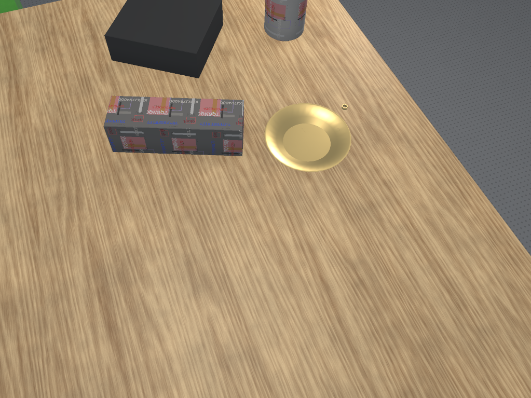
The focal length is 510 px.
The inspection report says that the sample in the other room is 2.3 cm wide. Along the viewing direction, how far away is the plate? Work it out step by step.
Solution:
Actual size ~ 14.2 cm
Opposite edges: (264, 137), (351, 137)
Size in the image = 351 - 264 = 87 px
Distance = focal length * actual size / size in the image = 510 * 14.2 / 87 = 83.2 cm
